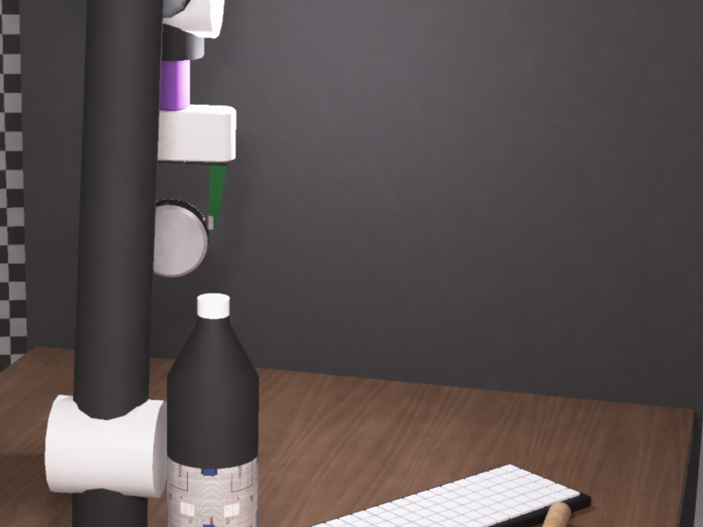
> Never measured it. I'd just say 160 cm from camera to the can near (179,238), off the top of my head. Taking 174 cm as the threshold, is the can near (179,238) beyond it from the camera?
Yes
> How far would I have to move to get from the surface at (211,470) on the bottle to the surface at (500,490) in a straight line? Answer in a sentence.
My estimate is 45 cm.
